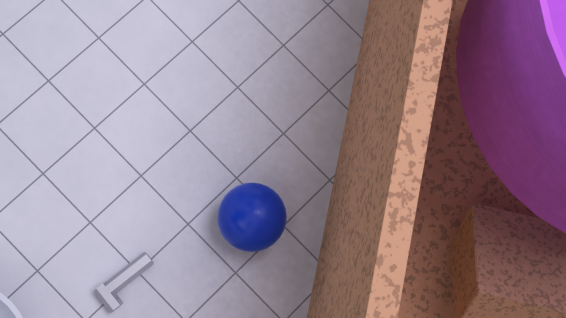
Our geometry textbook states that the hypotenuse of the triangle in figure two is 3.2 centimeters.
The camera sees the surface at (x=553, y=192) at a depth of 41.3 centimeters.
